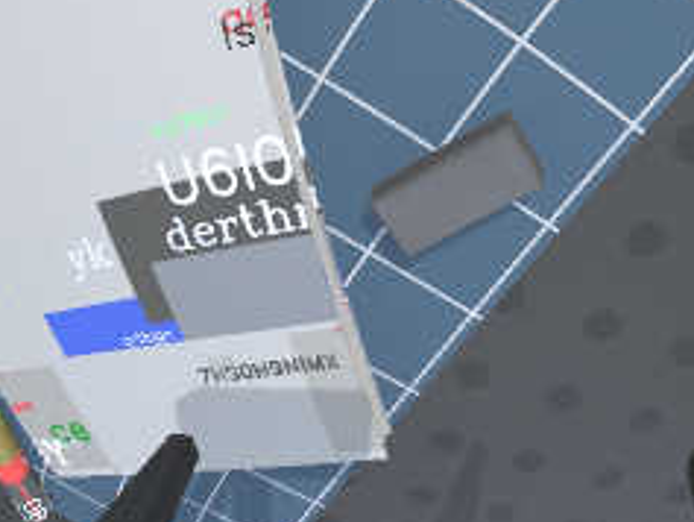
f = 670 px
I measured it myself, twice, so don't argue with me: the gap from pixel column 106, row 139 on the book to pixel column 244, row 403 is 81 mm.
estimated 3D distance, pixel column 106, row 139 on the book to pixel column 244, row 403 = 81 mm
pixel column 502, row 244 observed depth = 161 mm
